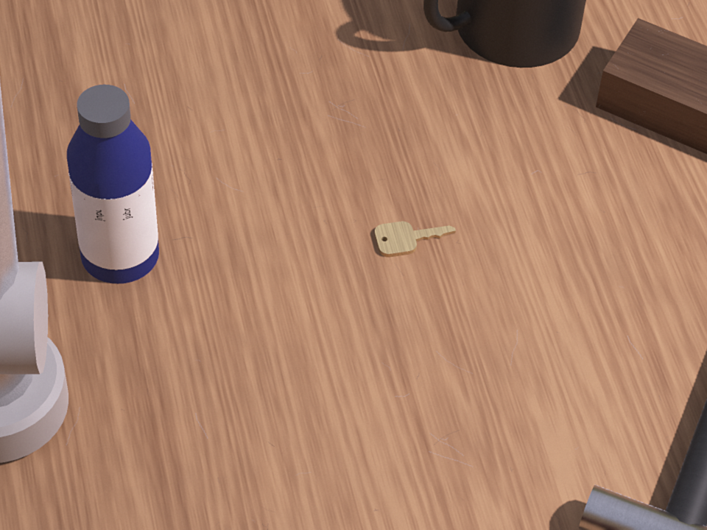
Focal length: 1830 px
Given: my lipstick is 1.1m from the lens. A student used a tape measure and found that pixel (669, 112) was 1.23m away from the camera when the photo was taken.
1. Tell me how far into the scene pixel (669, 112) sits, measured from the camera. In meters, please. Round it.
It's 1.23m away.
